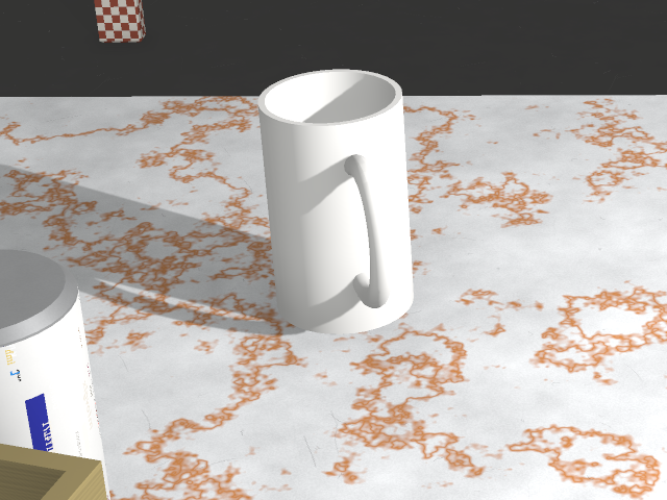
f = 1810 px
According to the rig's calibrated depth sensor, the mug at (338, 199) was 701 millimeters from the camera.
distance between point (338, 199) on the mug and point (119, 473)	136 millimeters
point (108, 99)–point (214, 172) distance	118 millimeters
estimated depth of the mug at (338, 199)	701 millimeters
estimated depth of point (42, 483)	546 millimeters
